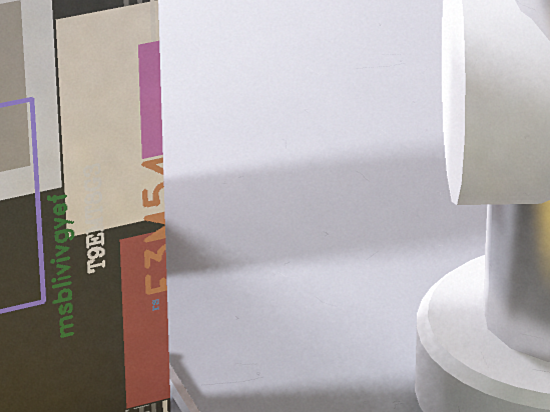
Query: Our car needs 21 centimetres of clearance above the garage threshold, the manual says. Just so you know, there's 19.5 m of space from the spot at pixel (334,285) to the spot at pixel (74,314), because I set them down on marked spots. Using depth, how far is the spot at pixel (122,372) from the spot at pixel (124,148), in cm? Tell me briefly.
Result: Around 8.4 centimetres.
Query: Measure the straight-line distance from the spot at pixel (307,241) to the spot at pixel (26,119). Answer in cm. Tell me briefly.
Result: Around 26.4 centimetres.
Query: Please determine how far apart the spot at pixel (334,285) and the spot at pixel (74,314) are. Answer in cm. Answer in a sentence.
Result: About 19.5 centimetres, going by the photo. Is 19.5 m a typo?
